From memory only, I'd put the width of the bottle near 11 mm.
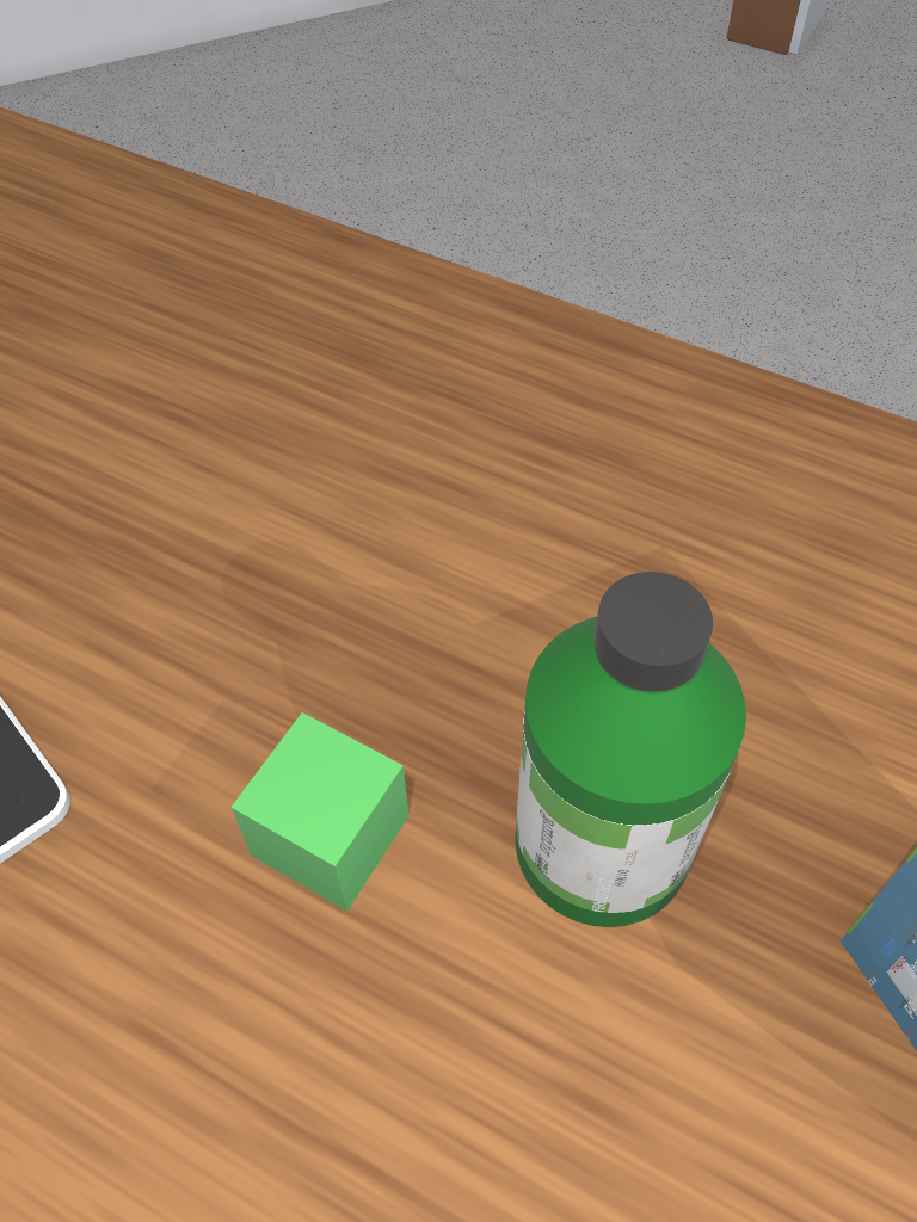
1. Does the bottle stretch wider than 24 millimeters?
Yes.
